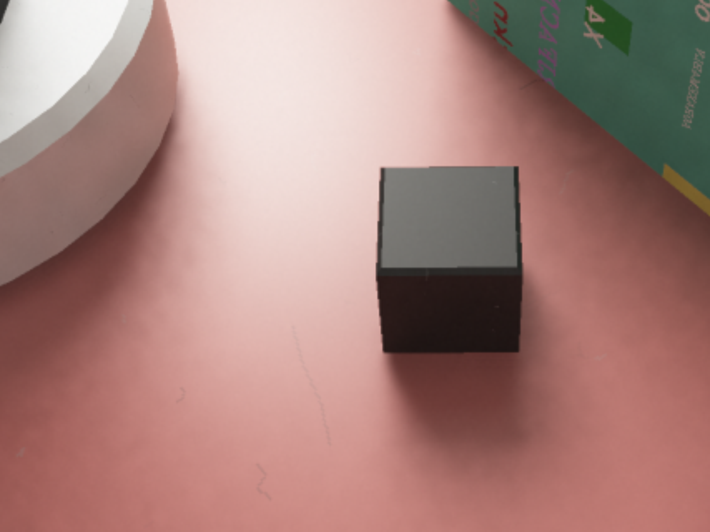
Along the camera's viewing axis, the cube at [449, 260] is 251 millimetres out.
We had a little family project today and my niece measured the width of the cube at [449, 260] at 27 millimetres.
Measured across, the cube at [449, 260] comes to 27 millimetres.
